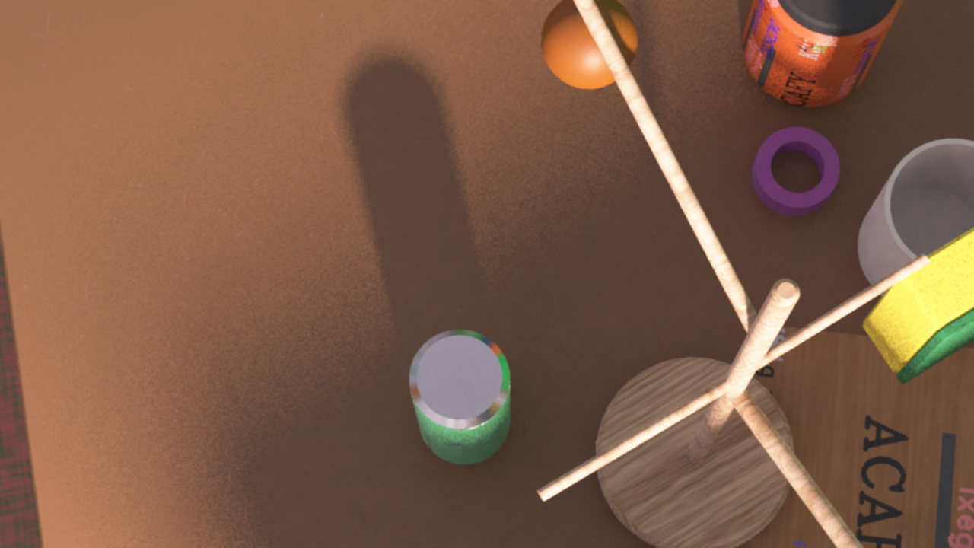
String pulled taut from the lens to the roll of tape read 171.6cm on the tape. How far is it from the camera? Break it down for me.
Depth ≈ 171.6 cm (as stated)
There's nothing to calculate: the depth is 171.6 cm.
